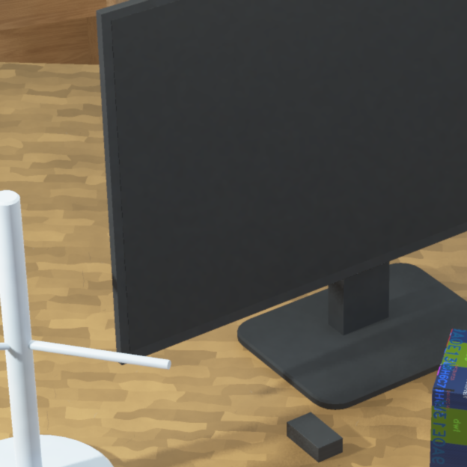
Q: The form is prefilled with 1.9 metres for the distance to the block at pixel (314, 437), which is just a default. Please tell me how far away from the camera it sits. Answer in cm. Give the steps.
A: Physical span ≈ 3.1 cm
Edges: (303, 450), (325, 424)
Span in the image = √((325 - 303)² + (450 - 424)²) = 34 px
Focal length ≈ 2370 px
Distance from the camera = focal length × physical span / span in the image = 2370 × 3.1 / 34 = 216.1 cm
